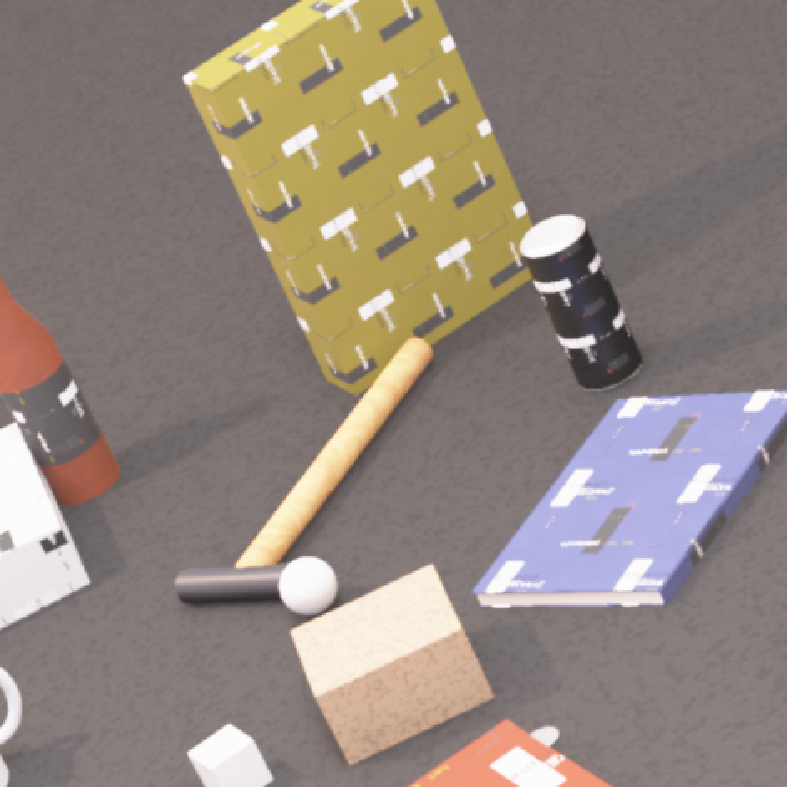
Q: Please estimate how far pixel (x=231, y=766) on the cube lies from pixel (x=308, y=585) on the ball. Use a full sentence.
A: The direct distance between pixel (x=231, y=766) on the cube and pixel (x=308, y=585) on the ball works out to 0.7ft.
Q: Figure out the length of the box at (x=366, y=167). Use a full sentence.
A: The overall length of the box at (x=366, y=167) works out to 1ft.
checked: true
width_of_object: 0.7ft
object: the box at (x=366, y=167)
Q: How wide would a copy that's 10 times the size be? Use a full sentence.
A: It works out to 7ft.
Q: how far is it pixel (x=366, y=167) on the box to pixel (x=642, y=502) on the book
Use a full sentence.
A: Measured point to point, pixel (x=366, y=167) on the box and pixel (x=642, y=502) on the book are 1.5ft apart.
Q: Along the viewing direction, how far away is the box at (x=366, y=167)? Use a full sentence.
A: The z-distance from the camera to the box at (x=366, y=167) is 10.4ft.
